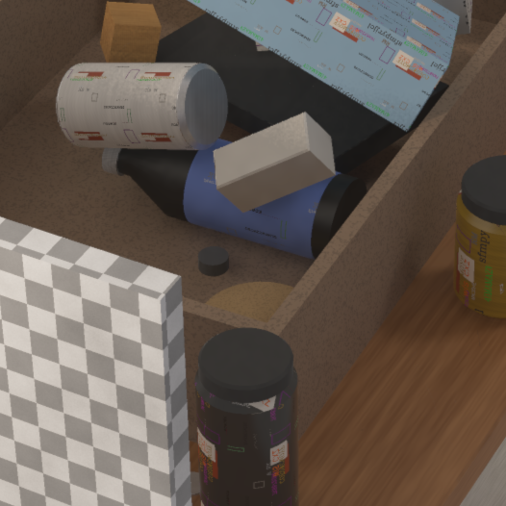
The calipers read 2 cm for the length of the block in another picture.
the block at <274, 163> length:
9 cm
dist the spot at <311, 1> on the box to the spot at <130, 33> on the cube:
23 cm
